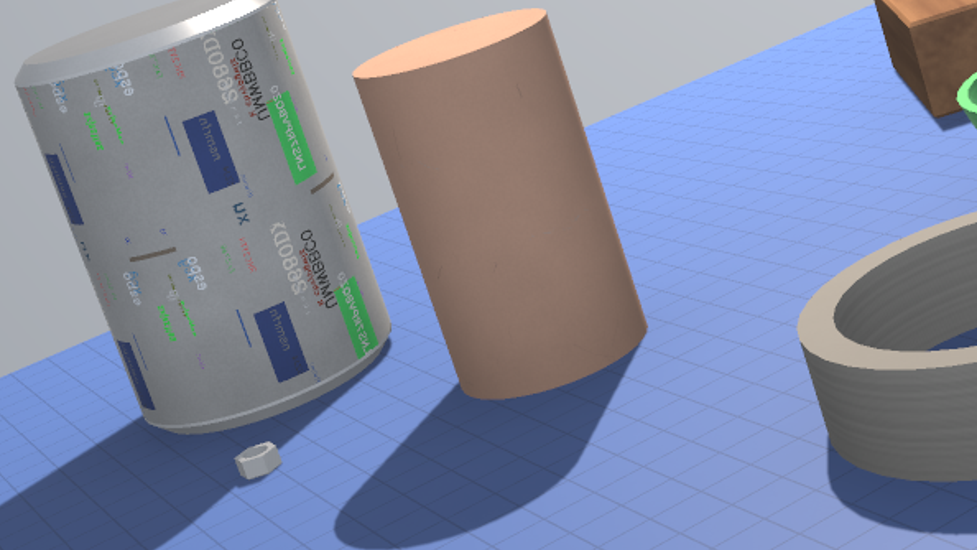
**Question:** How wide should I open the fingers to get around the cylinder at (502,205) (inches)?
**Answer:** 2

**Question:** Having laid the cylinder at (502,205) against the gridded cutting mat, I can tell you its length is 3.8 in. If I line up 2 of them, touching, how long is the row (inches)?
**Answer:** 7.6

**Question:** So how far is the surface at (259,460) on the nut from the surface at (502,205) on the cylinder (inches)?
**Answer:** 3.6

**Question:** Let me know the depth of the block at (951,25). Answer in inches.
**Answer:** 25.3

